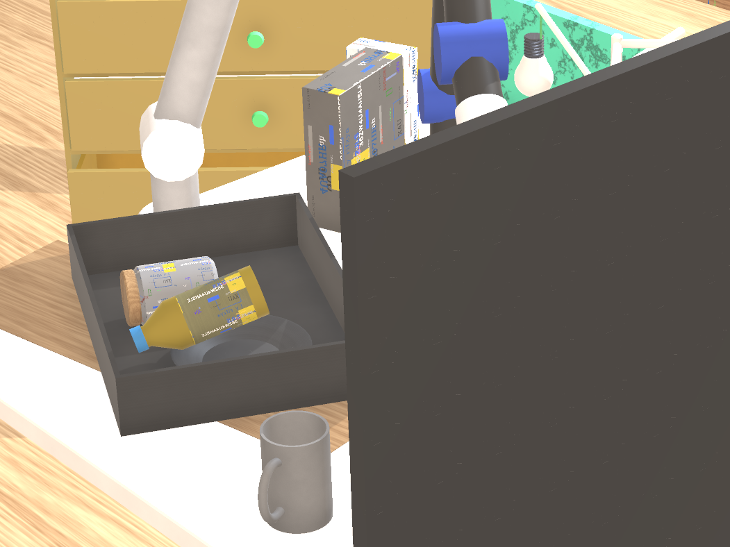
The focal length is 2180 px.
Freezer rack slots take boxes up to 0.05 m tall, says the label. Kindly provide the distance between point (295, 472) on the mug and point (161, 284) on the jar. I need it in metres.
roughly 0.47 m
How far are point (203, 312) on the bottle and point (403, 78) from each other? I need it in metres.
The distance is about 0.56 m.
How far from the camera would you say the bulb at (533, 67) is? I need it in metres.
I'd estimate 2.73 m.
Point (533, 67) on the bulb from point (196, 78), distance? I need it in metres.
0.42 m or so.
